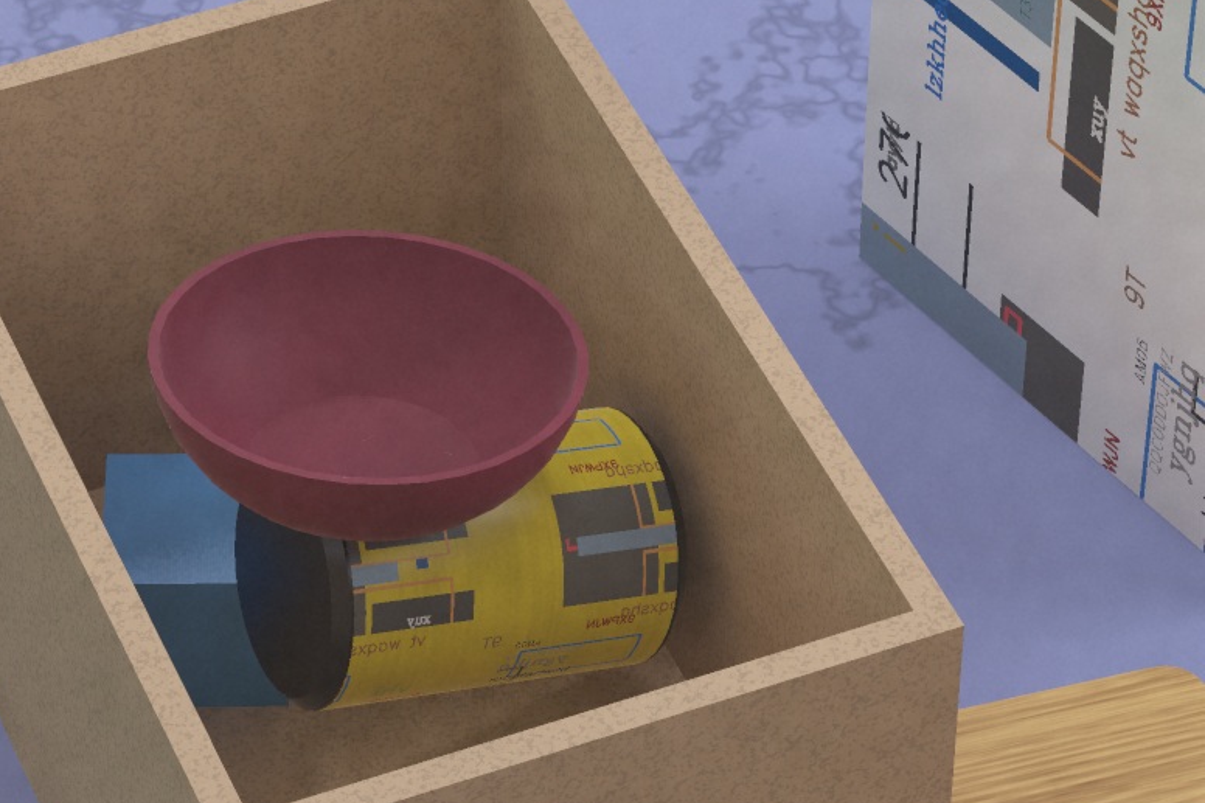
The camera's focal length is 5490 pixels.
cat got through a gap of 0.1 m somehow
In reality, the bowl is 0.12 m wide.
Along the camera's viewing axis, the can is 1.51 m out.
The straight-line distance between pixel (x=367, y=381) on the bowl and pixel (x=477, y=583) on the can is 0.07 m.
